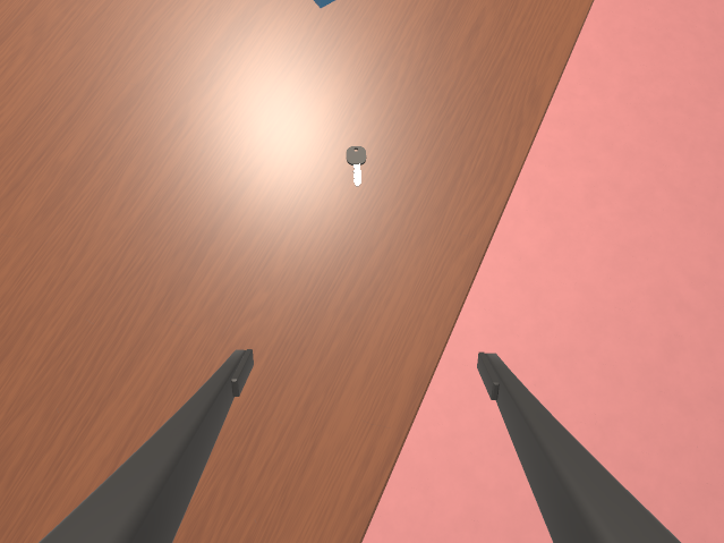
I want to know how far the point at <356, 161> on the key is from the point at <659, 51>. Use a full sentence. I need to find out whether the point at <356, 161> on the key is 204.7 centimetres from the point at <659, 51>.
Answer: Measured in 3D, the distance from the point at <356, 161> on the key to the point at <659, 51> is 167.3 centimetres.
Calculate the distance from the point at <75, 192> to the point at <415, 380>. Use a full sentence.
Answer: Going straight from the point at <75, 192> to the point at <415, 380> covers 35.3 centimetres.
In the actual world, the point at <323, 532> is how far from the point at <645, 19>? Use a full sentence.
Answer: The segment joining the point at <323, 532> and the point at <645, 19> has a length of 196.2 centimetres.
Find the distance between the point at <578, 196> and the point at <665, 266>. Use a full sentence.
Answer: Taking depth into account, the point at <578, 196> and the point at <665, 266> are 32.9 centimetres apart.
